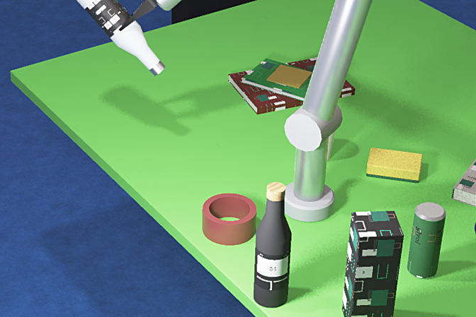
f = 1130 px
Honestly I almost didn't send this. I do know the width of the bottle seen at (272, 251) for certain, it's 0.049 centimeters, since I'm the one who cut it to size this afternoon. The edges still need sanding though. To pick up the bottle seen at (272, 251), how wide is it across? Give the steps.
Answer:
0.049 centimeters can't be right, so I'll go by the picture.
Depth ≈ 187.2 cm
Endpoints: (255, 244), (290, 246)
Span in the image = sqrt((290 - 255)^2 + (246 - 244)^2) = 35 px
Real span = depth * span in the image / focal length = 187.2 * 35 / 1130 = 5.8 cm
